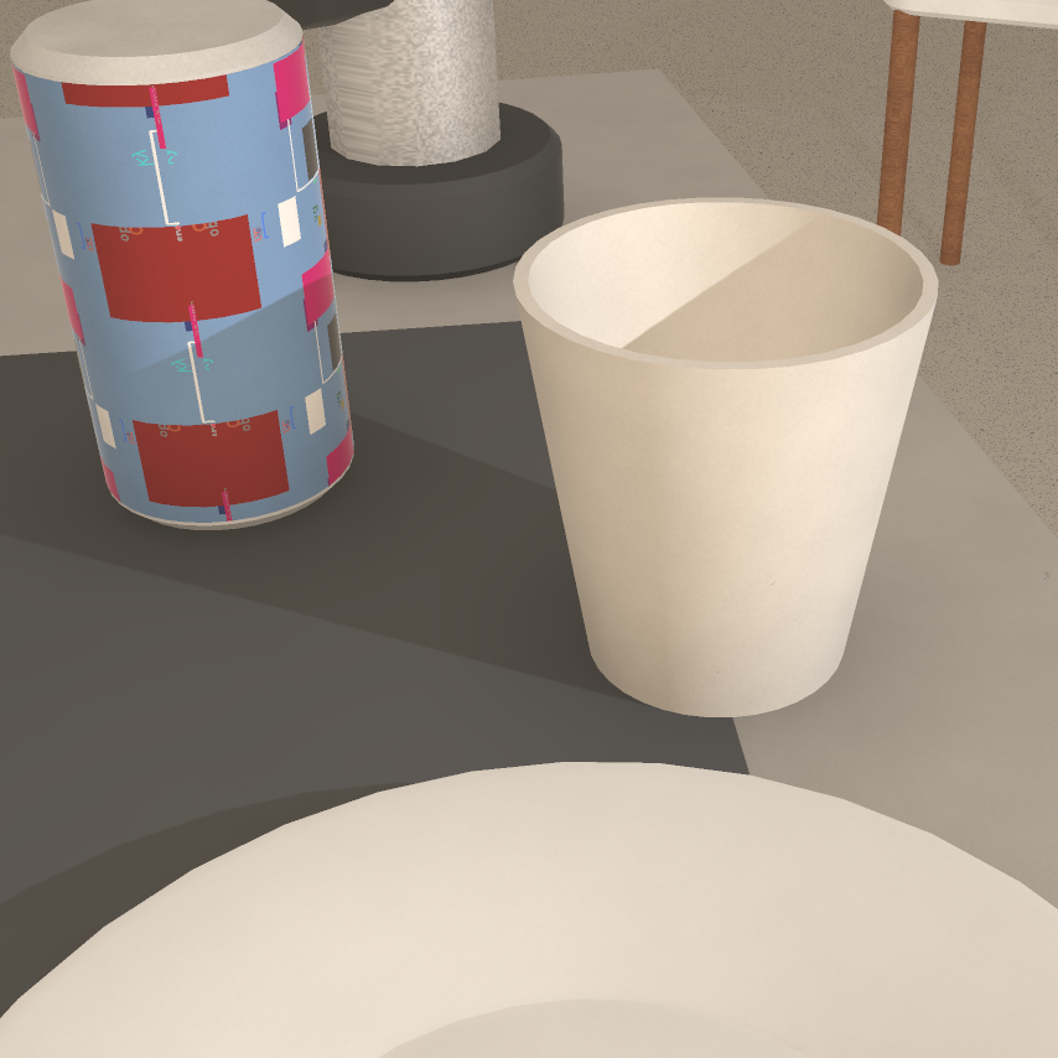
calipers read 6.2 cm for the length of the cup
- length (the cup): 6.2 cm
